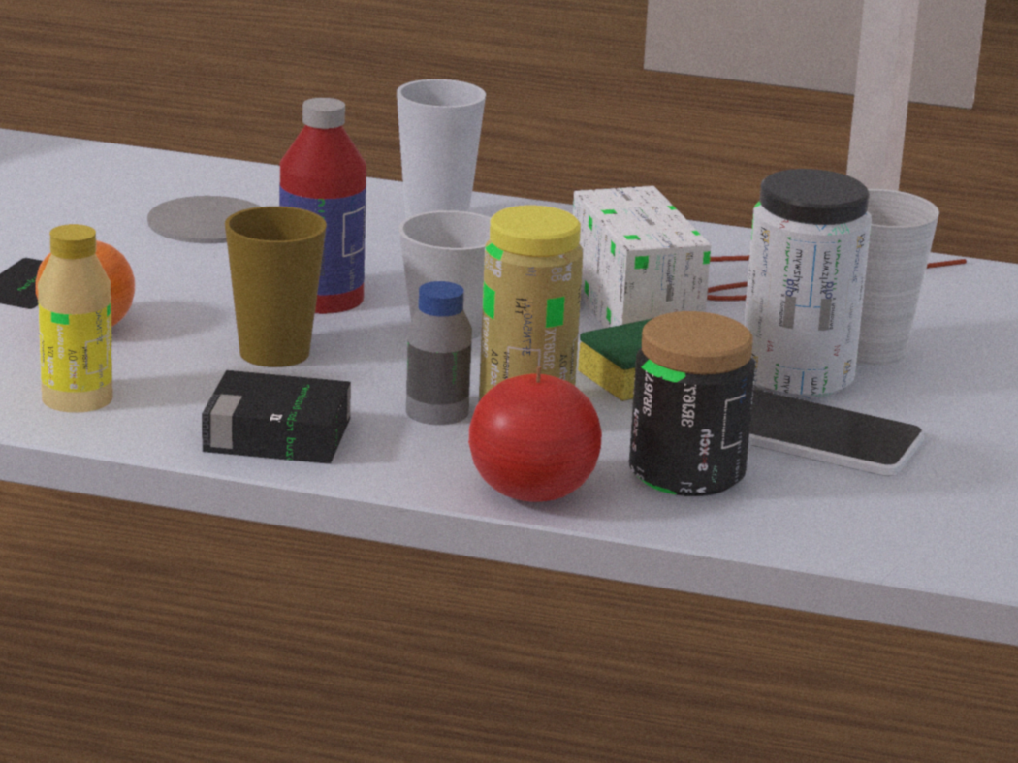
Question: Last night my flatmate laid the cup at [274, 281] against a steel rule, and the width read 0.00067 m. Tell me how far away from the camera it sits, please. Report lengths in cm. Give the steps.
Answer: 0.00067 m can't be right, so I'll go by the picture.
Physical span ~ 5.9 cm
Edges: (232, 286), (317, 286)
Span in the image = 317 - 232 = 85 px
Focal length ~ 2640 px
Distance = focal length * physical span / span in the image = 2640 * 5.9 / 85 = 183.2 cm
